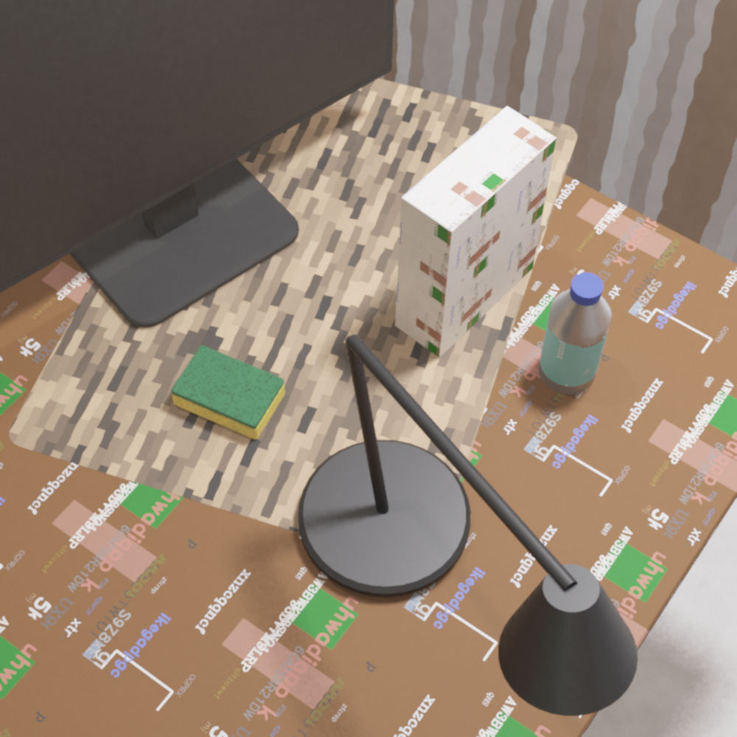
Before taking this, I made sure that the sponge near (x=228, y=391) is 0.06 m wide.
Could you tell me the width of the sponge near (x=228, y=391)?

0.06 m.

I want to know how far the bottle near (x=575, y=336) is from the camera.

1.18 m.

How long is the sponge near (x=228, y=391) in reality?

0.09 m.

